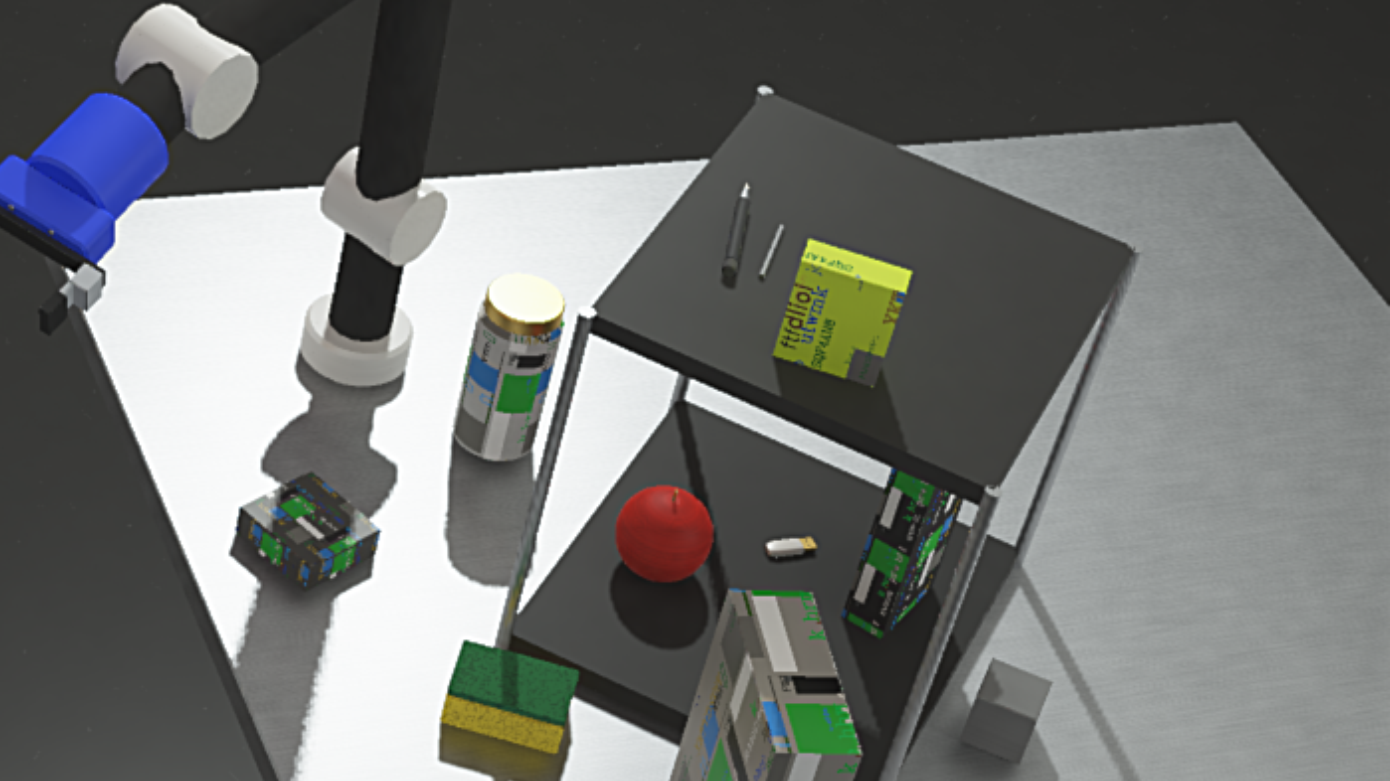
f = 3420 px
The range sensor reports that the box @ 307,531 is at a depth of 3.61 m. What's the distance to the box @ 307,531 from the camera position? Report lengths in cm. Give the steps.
Depth = 361.0 cm (your figure)
No estimate is needed, so the answer is 361.0 cm.
